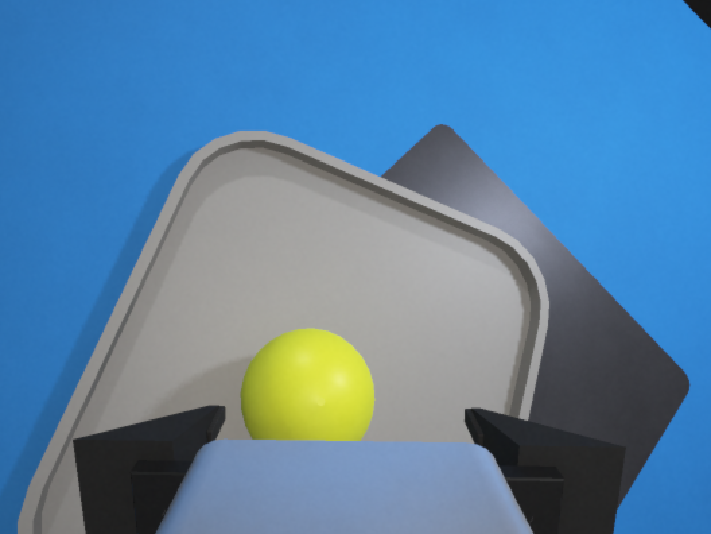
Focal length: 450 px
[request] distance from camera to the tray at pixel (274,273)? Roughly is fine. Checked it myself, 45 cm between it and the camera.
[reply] 45 cm.
